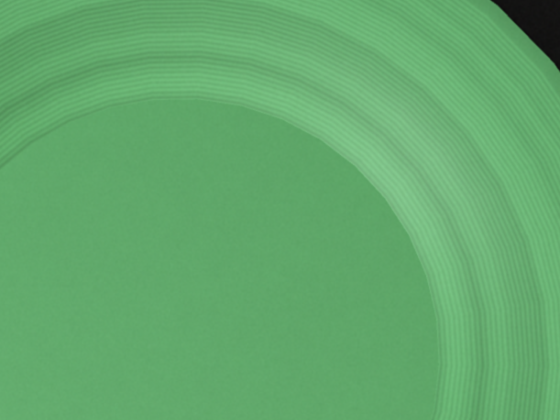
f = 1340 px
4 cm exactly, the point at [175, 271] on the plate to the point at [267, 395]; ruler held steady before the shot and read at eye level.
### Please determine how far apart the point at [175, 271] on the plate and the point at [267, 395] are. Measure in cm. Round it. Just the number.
4

